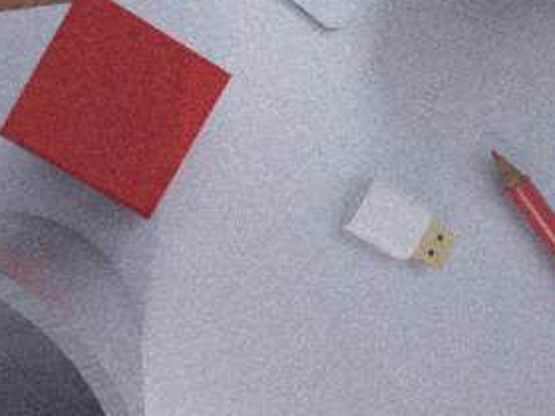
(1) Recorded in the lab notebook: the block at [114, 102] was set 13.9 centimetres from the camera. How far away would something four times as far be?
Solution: 55.6 centimetres
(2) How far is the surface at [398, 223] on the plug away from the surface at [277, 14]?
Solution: 7.3 centimetres
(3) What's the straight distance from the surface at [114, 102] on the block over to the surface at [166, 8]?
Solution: 5.5 centimetres
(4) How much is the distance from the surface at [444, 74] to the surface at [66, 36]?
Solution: 12 centimetres
